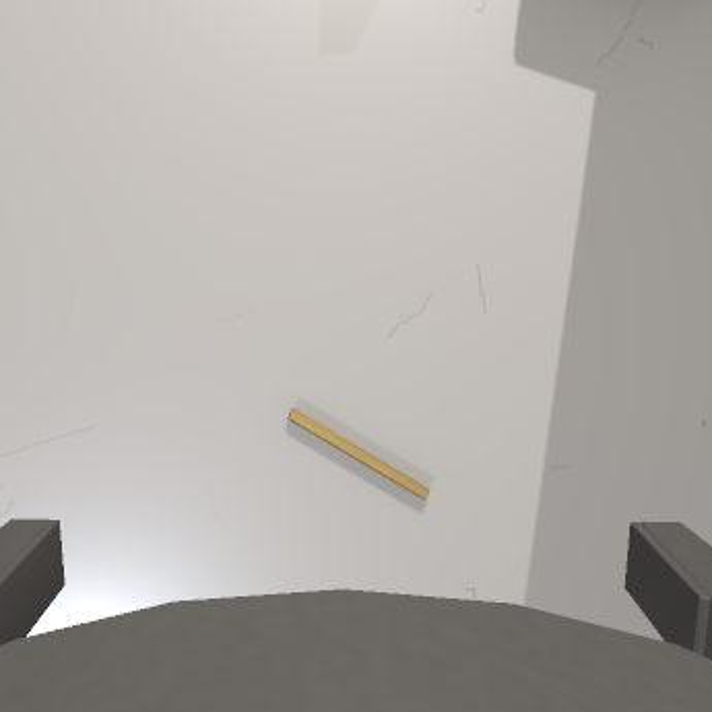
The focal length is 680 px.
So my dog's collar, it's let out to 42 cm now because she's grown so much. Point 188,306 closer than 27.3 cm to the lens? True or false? true
